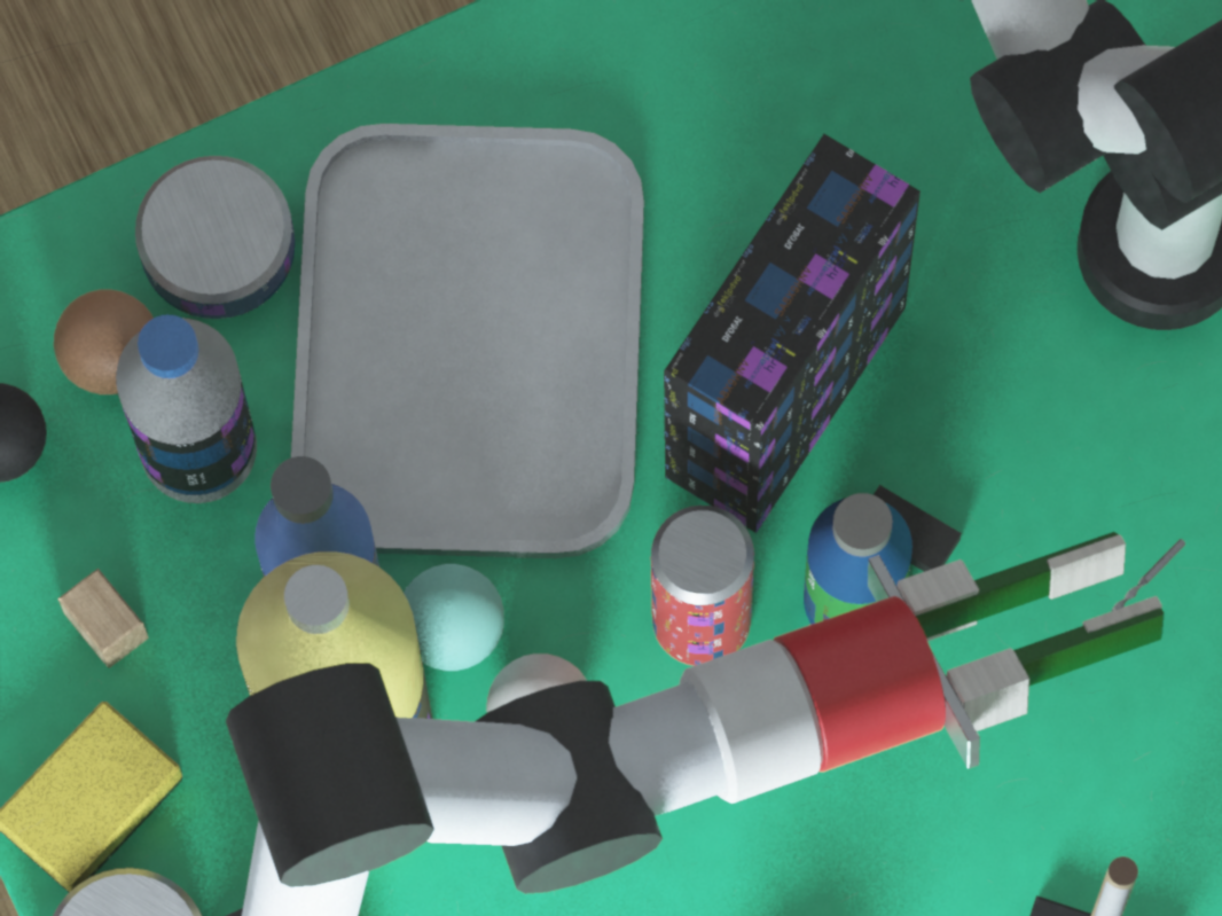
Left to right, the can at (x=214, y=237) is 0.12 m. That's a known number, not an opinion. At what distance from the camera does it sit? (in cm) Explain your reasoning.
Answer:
Actual size = 12.0 cm (your figure)
Edge pixels: (140, 258), (290, 216)
Size in pixels = sqrt((290 - 140)^2 + (258 - 216)^2) = 156 px
Focal length ≈ 5280 px
Depth = focal length * actual size / size in pixels = 5280 * 12.0 / 156 = 406.2 cm
